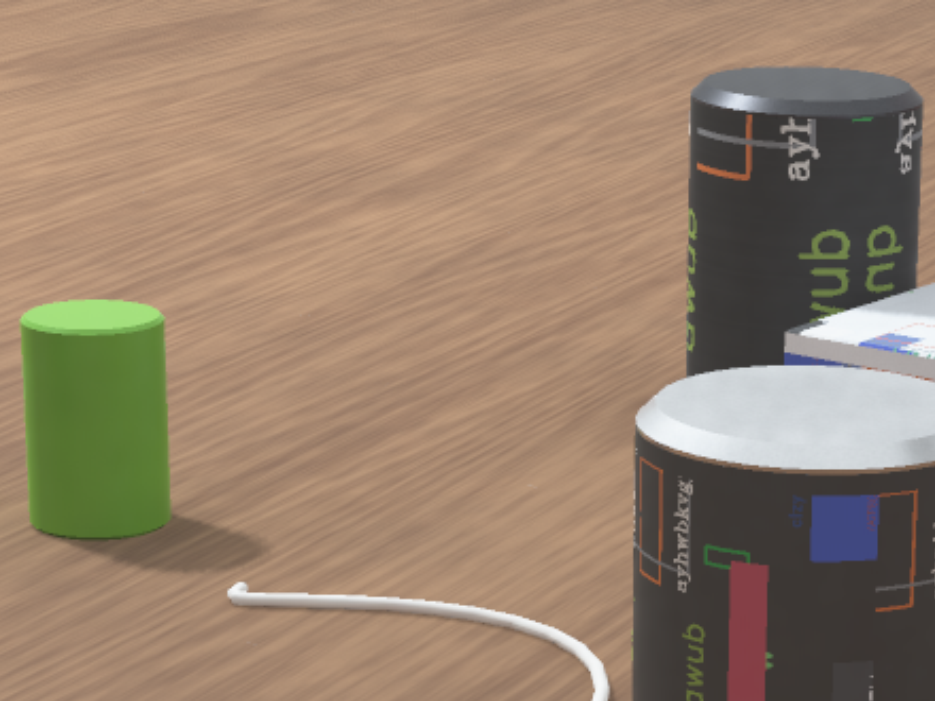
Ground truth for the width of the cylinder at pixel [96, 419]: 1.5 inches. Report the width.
1.5 inches
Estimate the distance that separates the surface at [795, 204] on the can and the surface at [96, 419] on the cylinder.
about 9.1 inches
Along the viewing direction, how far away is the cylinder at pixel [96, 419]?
about 38.1 inches
